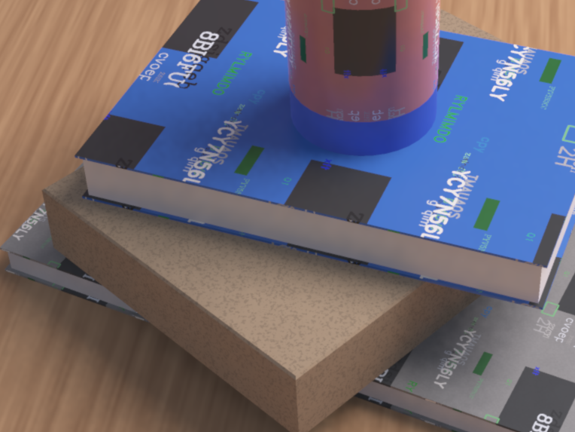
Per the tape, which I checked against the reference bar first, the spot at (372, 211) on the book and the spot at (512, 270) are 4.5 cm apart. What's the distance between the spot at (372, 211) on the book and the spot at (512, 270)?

4.5 cm

